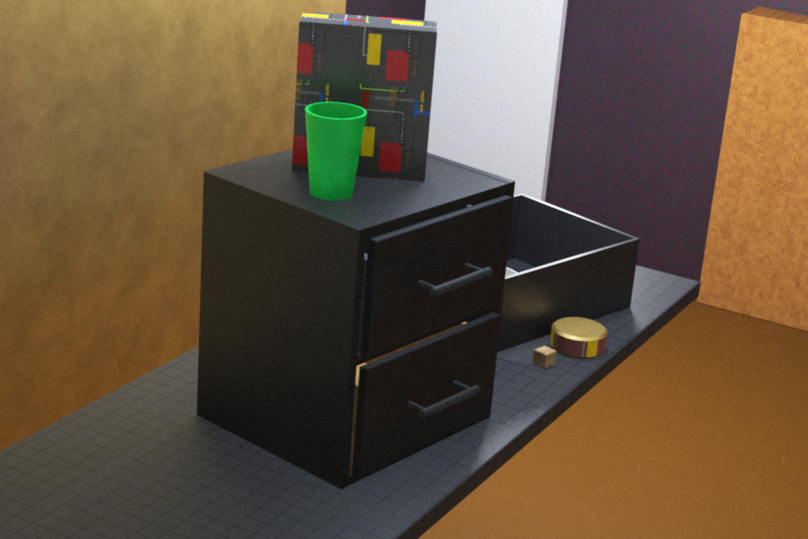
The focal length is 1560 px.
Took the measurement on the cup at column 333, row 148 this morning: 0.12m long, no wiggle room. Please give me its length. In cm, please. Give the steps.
Real size ≈ 12.0 cm, as given
There's nothing to calculate: the length is 12.0 cm.
